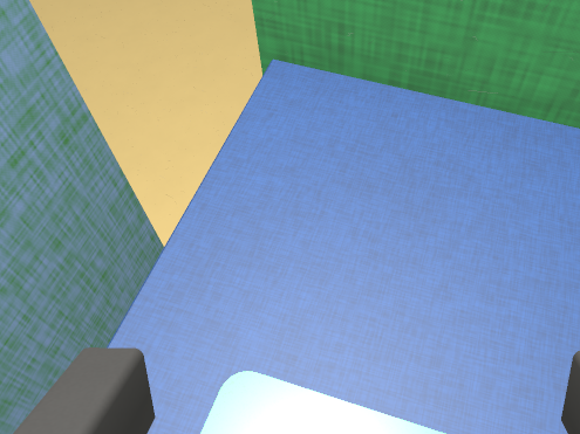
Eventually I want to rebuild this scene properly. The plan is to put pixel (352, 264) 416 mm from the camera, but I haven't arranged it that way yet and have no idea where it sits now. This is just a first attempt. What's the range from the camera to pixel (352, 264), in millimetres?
Roughly 331 mm.
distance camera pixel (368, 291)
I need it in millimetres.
Roughly 319 mm.
